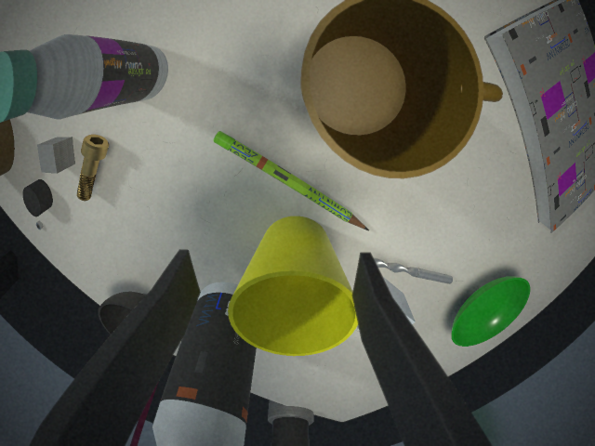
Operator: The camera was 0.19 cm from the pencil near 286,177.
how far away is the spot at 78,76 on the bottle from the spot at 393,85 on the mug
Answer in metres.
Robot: 0.19 meters
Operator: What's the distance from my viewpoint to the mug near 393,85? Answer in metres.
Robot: 0.16 meters
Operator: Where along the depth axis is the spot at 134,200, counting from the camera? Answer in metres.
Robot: 0.21 meters
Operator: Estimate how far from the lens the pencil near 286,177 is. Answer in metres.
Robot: It looks closer to 0.19 meters, so I'd double-check that 0.19 cm.
